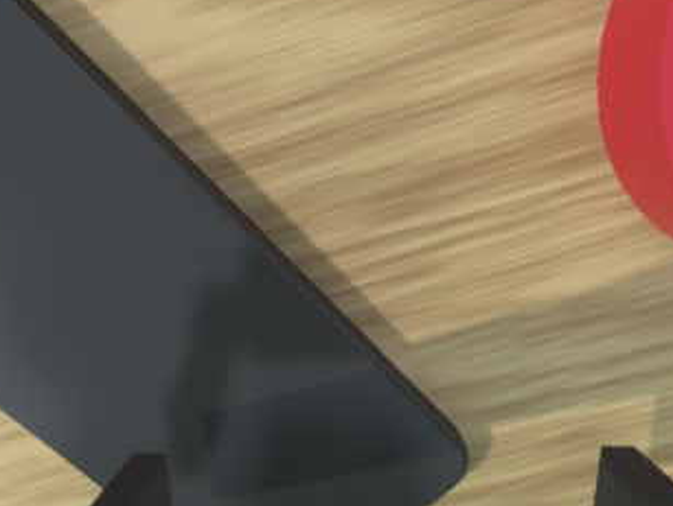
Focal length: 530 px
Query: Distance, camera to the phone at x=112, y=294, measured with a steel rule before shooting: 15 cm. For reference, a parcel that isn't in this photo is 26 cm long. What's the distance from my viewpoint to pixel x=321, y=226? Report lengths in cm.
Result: about 15.6 cm
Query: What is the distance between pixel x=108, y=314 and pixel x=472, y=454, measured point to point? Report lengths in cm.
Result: about 12.2 cm
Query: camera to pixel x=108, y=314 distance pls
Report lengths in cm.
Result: about 15.1 cm
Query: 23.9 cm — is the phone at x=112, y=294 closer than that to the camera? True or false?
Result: true
